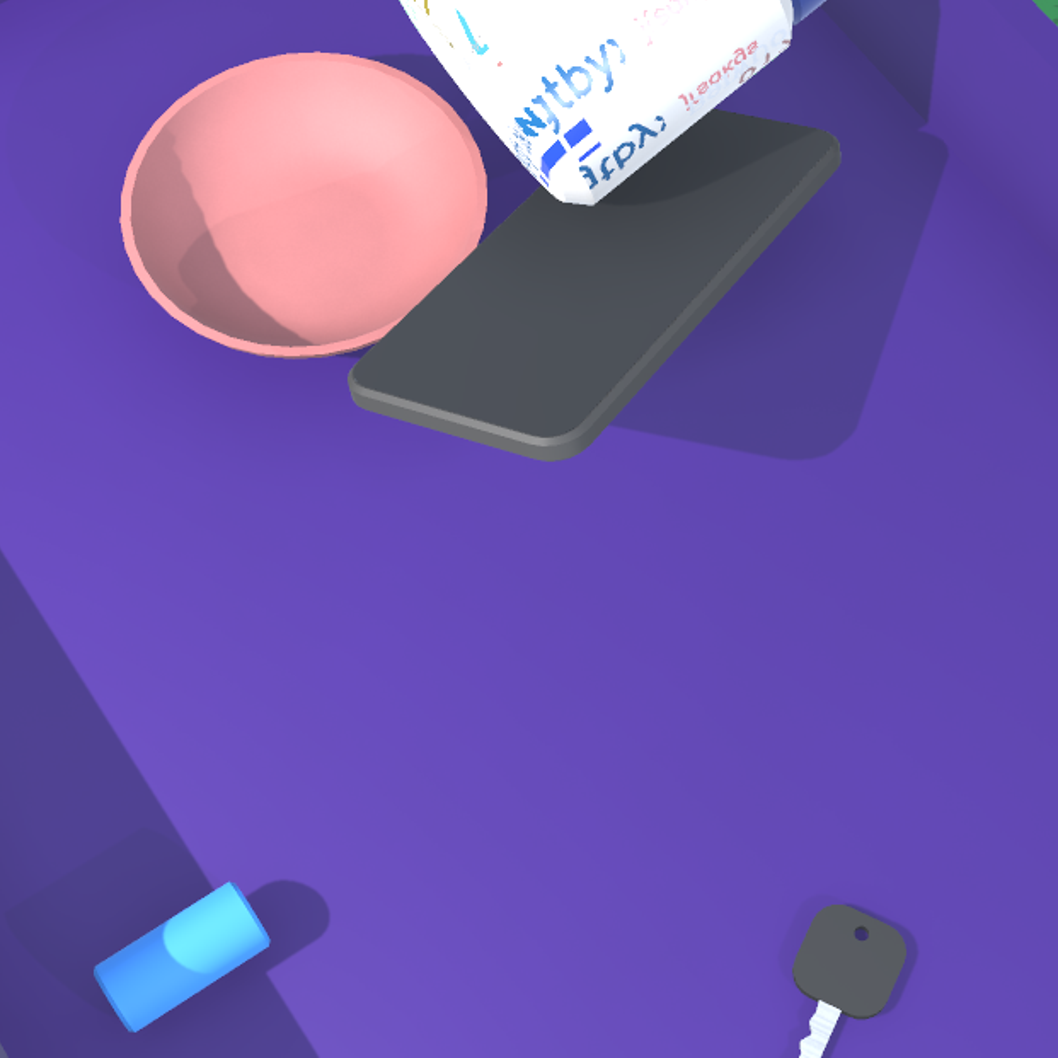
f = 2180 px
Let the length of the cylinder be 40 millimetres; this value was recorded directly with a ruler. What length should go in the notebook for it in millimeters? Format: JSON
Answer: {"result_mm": 40}
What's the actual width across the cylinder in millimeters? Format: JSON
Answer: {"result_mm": 18}
